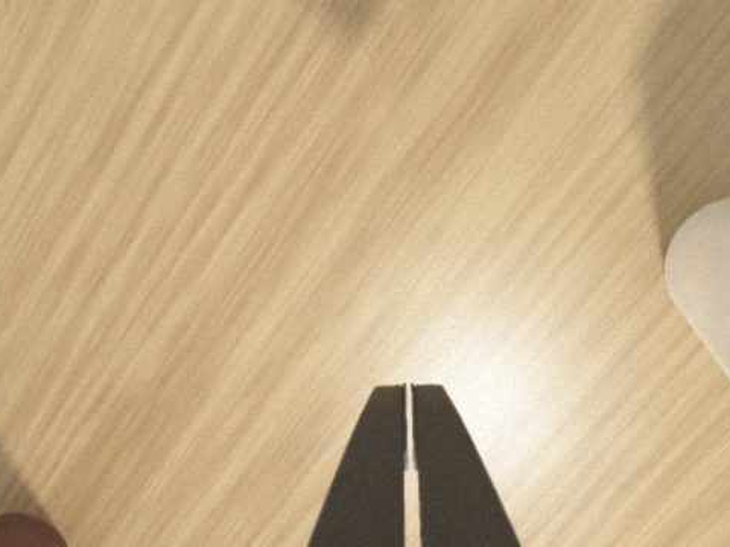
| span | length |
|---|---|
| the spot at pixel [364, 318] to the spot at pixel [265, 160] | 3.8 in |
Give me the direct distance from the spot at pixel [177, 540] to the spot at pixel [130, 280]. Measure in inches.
I get 6.5 in.
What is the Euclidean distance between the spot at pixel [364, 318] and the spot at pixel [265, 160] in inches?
It comes to 3.8 in.
